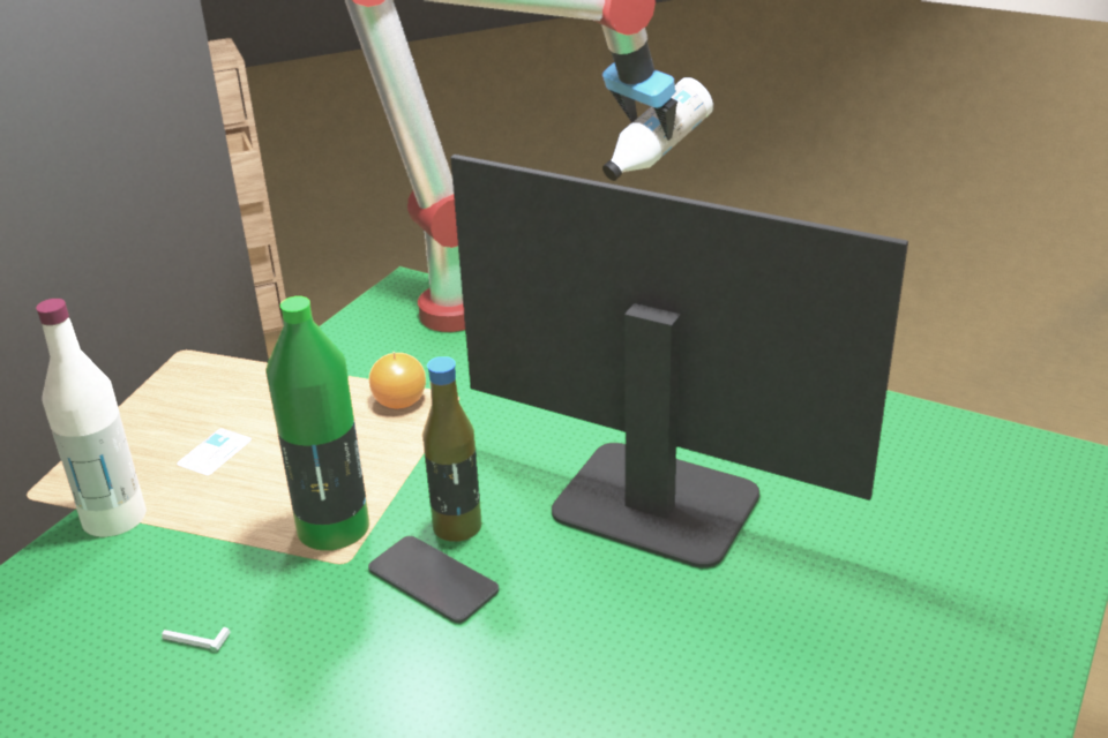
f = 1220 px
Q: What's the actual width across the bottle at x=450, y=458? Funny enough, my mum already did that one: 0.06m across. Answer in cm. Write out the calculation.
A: True size = 6.0 cm (from the question)
No estimate is needed, so the answer is 6.0 cm.
